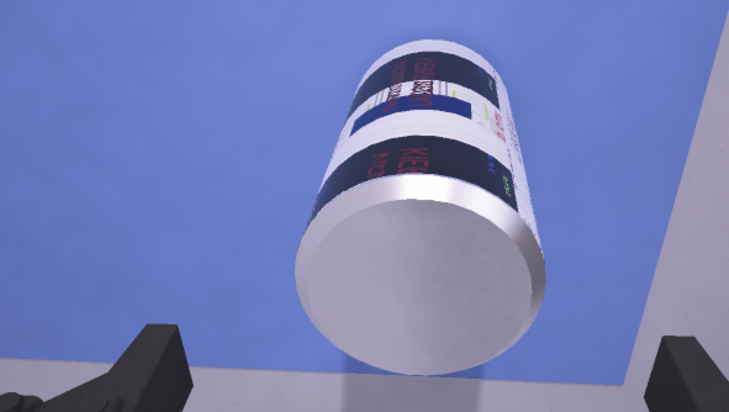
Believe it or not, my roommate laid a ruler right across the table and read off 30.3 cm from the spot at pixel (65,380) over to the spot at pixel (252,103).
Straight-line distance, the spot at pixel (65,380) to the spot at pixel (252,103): 30.3 cm.
